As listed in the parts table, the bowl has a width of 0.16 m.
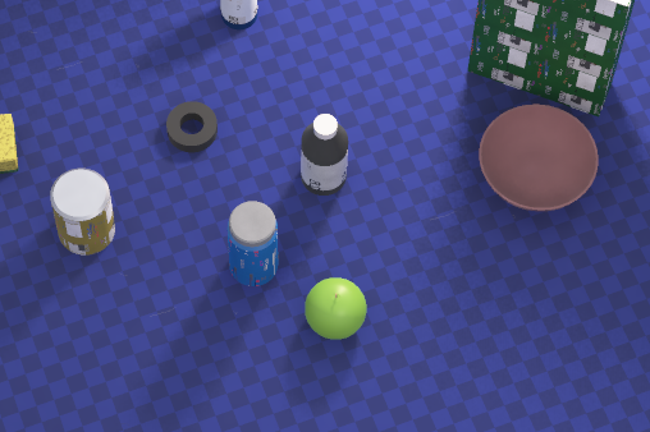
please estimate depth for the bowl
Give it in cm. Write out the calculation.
Real size ~ 16.0 cm, as given
Edges: (480, 158), (598, 158)
Apparent size = 598 - 480 = 118 px
Focal length ~ 2130 px
Depth = focal length * real size / apparent size = 2130 * 16.0 / 118 = 288.8 cm
